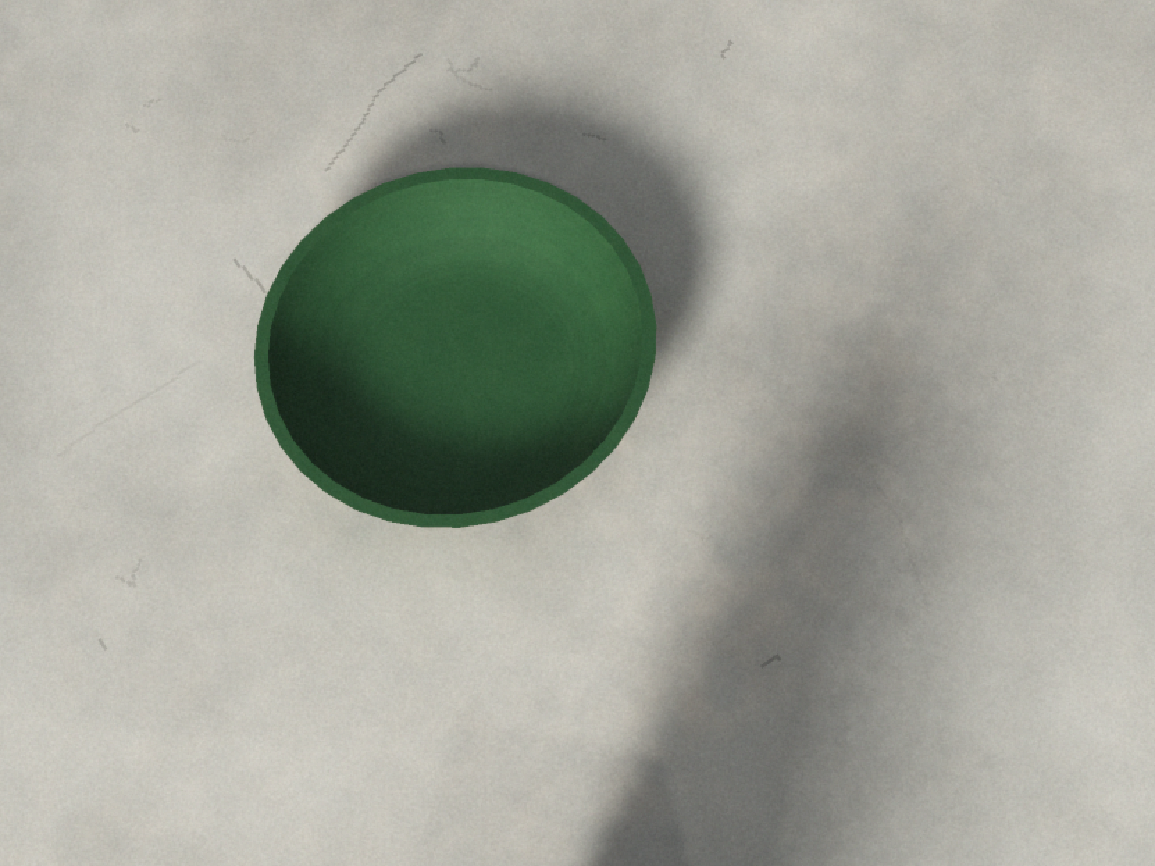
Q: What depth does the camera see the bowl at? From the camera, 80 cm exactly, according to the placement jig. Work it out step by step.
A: Distance from the camera ≈ 80.0 cm (your figure)
No estimate is needed, so the answer is 80.0 cm.
